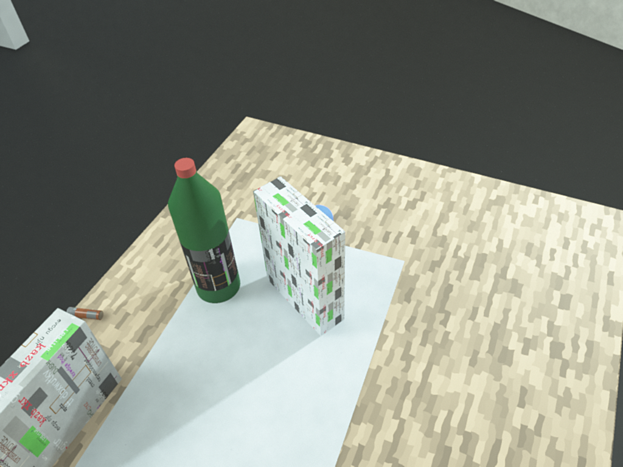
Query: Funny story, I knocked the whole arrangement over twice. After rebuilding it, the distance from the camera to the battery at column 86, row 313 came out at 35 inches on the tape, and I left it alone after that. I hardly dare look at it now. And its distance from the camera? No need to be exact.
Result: 35 inches
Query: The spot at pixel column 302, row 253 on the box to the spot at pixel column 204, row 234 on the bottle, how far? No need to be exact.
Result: approximately 6 inches
